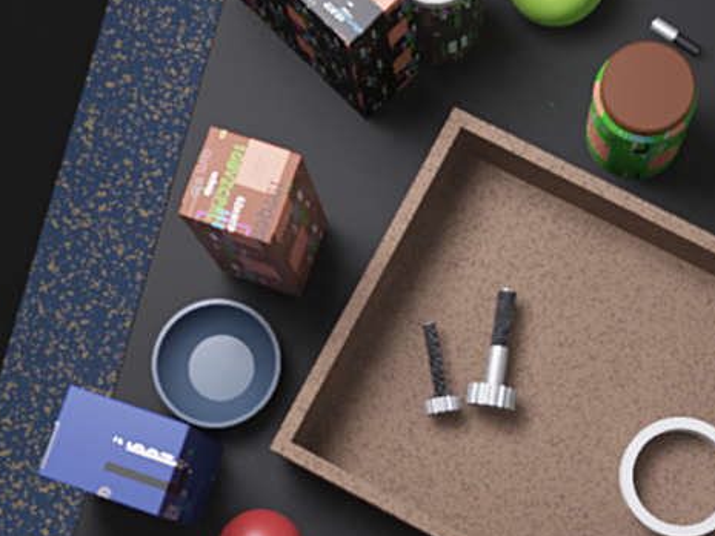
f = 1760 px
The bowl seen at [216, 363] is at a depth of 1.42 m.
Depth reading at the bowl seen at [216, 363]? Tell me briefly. Using the given value, 1.42 m.
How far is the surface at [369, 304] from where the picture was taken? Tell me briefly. 1.37 m.
